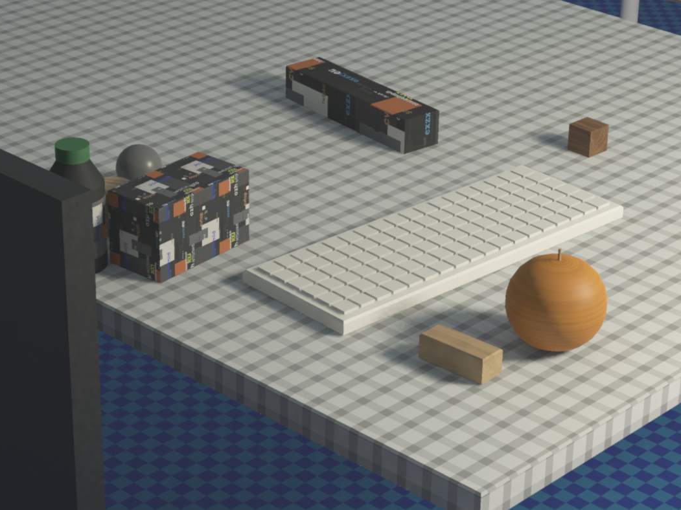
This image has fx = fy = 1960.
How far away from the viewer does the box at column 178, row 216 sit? 170.4 cm.
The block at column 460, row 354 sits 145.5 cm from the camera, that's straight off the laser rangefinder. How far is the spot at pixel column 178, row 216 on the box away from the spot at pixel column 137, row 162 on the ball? 16.3 cm.
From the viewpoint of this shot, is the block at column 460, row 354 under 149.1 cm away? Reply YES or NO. YES.
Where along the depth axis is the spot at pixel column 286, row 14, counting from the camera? 219.5 cm.
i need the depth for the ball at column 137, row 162 173.2 cm.
